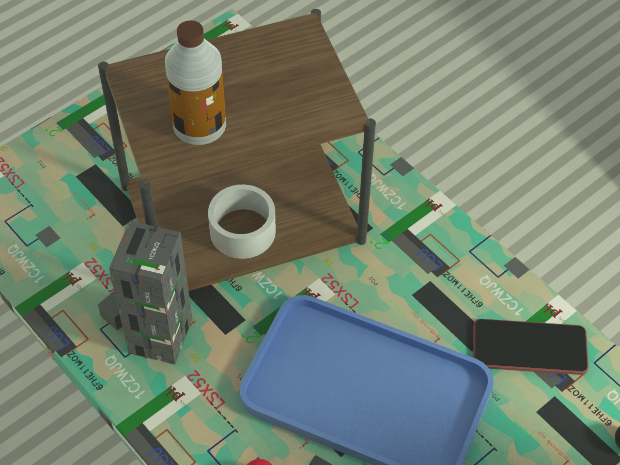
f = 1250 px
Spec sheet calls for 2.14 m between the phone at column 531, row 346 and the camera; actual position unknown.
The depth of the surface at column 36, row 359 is 2.48 m.
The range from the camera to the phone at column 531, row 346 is 1.66 m.
